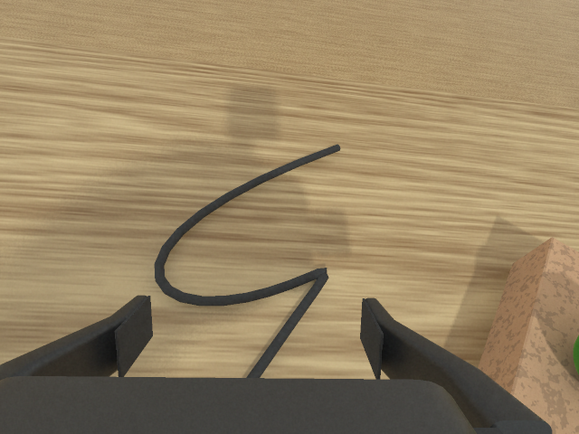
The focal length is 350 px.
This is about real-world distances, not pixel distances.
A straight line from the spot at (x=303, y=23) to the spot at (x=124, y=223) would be 1939 millimeters long.
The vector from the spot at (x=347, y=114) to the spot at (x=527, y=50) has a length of 2383 millimeters.
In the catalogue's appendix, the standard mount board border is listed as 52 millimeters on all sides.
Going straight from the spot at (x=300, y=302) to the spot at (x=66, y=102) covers 226 millimeters.
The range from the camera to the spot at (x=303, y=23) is 1852 millimeters.
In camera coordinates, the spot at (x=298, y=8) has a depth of 1937 millimeters.
